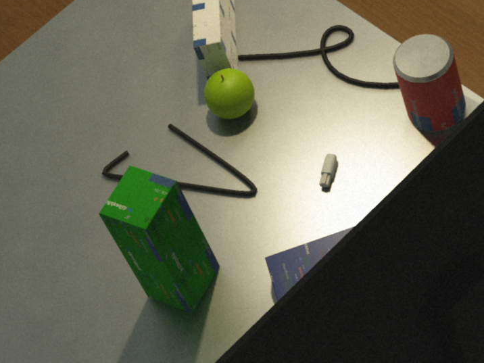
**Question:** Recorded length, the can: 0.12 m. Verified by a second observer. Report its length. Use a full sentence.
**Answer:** The true length of the can, not its pixel size, is 0.12 m.

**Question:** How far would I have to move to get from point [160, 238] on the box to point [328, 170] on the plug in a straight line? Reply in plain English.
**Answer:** Straight-line distance, point [160, 238] on the box to point [328, 170] on the plug: 0.26 m.

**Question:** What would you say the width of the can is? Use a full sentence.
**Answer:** The width of the can is 0.07 m.

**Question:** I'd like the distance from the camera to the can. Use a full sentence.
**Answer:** Seen from the camera, the can lies at a depth of 1.83 m.

